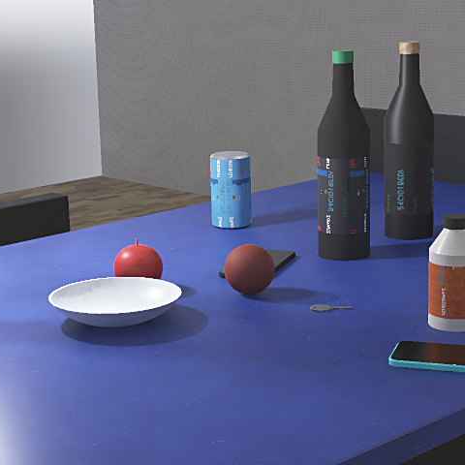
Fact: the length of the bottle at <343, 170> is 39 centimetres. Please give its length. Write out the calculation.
Actual span ≈ 39.0 cm (as stated)
No estimate is needed, so the answer is 39.0 cm.
